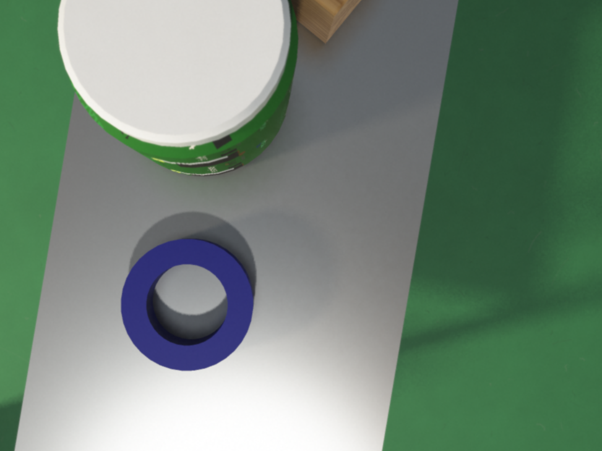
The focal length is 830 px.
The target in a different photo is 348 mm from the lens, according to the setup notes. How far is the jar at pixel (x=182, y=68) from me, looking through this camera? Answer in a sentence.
The depth at the jar at pixel (x=182, y=68) is 232 mm.

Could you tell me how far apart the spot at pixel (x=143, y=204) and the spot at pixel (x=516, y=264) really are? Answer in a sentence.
Measured point to point, the spot at pixel (x=143, y=204) and the spot at pixel (x=516, y=264) are 513 mm apart.

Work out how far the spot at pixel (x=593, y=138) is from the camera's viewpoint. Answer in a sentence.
The camera is separated from the spot at pixel (x=593, y=138) by 783 mm.

